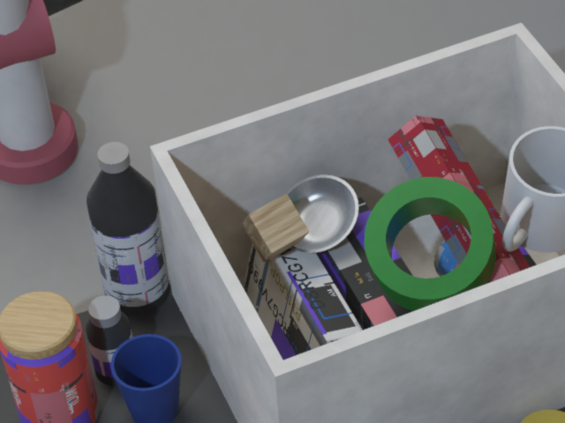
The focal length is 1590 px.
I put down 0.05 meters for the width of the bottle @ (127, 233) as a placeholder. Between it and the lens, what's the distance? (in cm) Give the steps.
Real span ≈ 6.6 cm
Edge pixels: (93, 234), (159, 222)
Span in the image = √((159 − 93)² + (234 − 222)²) = 67 px
Depth = focal length × real span / span in the image = 1590 × 6.6 / 67 = 156.6 cm
